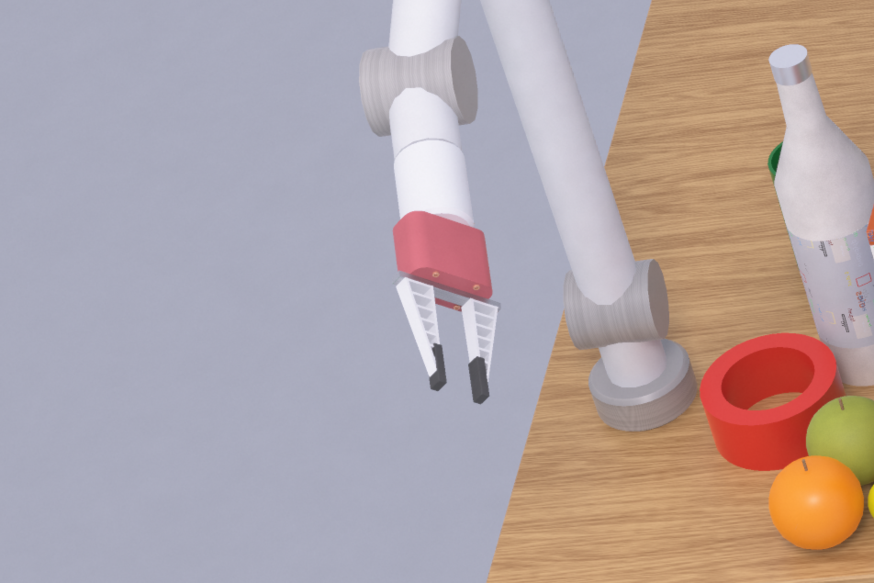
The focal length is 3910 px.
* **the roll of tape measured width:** 0.11m
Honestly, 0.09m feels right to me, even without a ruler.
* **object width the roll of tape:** 0.11m
